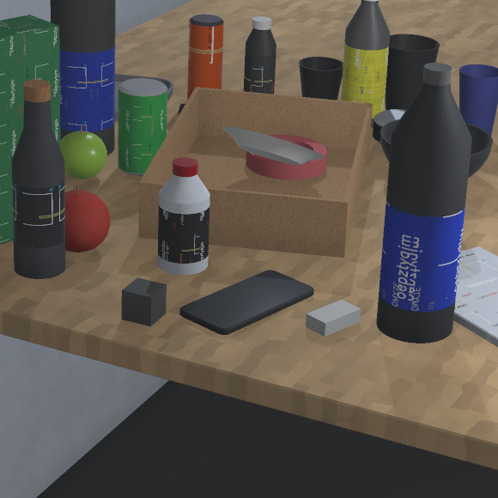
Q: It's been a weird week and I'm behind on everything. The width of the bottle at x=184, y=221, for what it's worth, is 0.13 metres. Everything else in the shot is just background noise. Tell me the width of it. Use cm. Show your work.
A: True size ≈ 13.0 cm (from the question)
No estimate is needed, so the answer is 13.0 cm.
